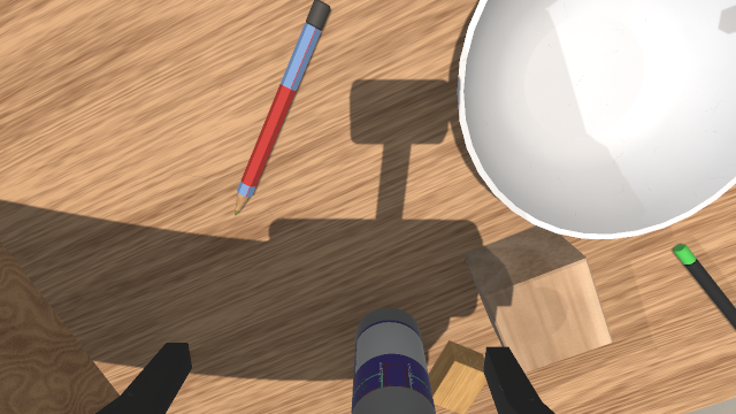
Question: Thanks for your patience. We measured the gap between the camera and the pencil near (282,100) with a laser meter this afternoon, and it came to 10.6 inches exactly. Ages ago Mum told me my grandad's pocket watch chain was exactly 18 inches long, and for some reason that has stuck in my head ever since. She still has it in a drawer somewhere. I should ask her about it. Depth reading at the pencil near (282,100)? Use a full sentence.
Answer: Relative to the camera, the pencil near (282,100) sits at a depth of 10.6 inches.

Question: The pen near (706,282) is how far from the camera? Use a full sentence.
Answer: The camera depth at the pen near (706,282) is 12.2 inches.

